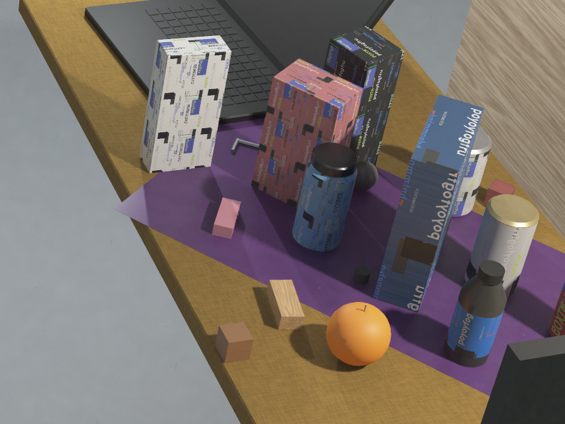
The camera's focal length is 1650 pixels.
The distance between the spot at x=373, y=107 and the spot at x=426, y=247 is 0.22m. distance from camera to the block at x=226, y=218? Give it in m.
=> ~1.64m.
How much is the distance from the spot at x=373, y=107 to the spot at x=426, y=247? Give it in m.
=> 0.22m.
